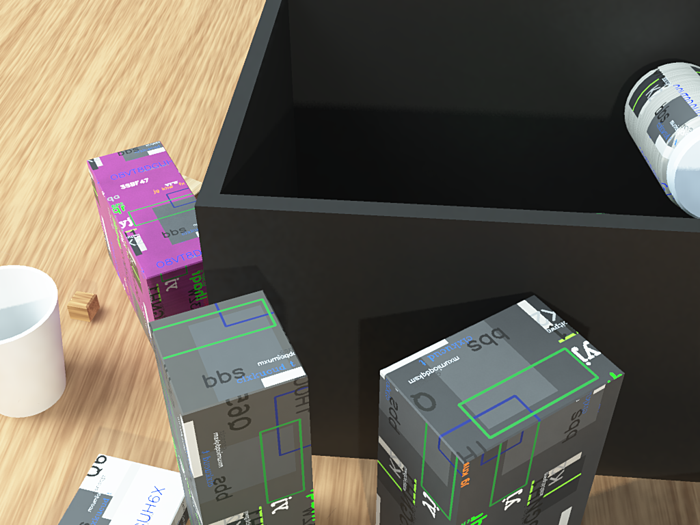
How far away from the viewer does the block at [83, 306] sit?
Approximately 0.74 m.
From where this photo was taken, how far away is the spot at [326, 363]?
Approximately 0.586 m.
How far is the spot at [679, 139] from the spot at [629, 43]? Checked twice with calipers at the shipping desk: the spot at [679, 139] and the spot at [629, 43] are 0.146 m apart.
0.146 m.
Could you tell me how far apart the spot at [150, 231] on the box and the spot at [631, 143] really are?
Approximately 0.417 m.
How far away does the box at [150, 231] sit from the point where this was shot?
Approximately 0.677 m.
